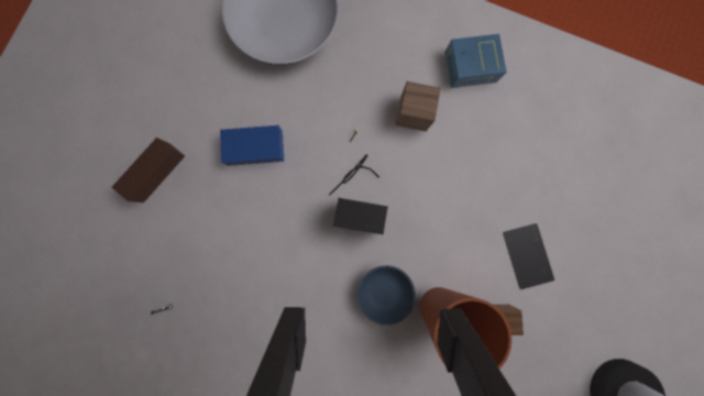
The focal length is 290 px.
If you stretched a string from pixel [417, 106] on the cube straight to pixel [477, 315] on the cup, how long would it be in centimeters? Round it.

Around 28 cm

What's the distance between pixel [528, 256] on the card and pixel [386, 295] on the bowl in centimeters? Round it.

Around 21 cm

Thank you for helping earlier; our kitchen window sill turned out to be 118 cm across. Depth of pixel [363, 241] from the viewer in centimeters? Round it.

Around 42 cm

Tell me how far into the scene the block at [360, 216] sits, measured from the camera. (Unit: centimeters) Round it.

Around 37 cm

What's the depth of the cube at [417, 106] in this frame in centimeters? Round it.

Around 39 cm

